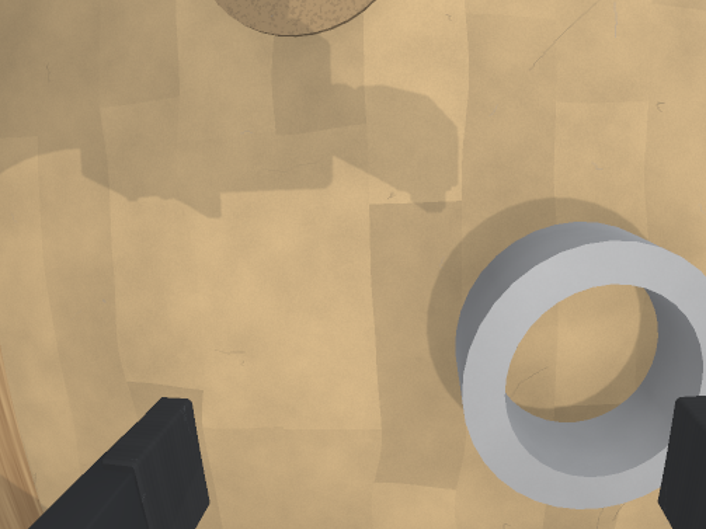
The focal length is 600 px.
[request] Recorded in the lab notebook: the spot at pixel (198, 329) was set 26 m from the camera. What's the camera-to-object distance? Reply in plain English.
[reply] About 26.2 centimetres, going by the photo. Is 26 m a typo?
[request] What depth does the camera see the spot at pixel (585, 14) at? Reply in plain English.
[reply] That's 21.7 centimetres.
